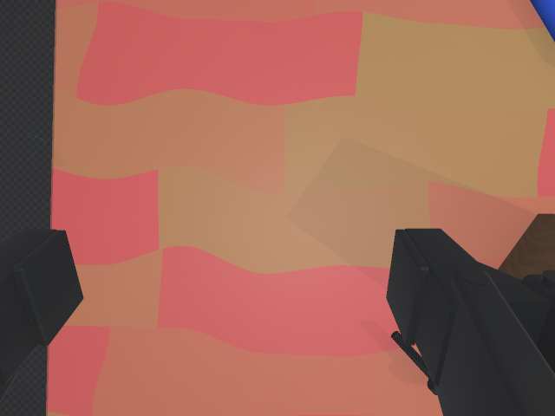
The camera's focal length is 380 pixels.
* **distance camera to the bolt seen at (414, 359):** 15.4 cm
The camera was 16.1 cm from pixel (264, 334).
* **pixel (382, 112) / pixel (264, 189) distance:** 6 cm
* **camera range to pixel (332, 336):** 16.1 cm
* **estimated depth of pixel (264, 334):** 16.1 cm
